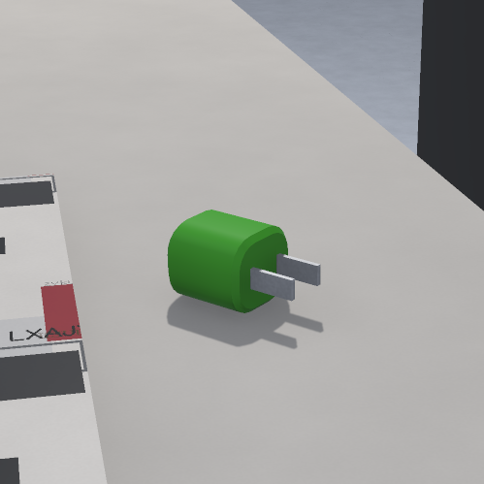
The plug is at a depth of 14.8 in.
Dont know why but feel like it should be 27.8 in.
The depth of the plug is 14.8 in.
